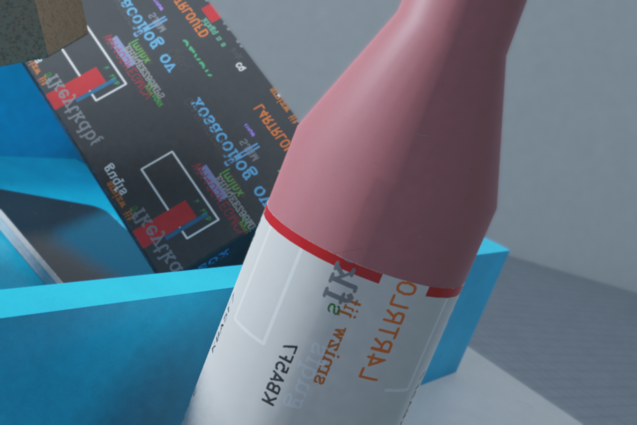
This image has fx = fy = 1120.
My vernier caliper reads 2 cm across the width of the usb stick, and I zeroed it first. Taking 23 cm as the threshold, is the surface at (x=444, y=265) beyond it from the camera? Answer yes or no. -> Yes
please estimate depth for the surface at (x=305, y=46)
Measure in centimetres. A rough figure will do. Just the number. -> 389
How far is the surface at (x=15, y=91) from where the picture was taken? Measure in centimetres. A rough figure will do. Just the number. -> 66
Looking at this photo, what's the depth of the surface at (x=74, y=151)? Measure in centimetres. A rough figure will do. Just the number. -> 73
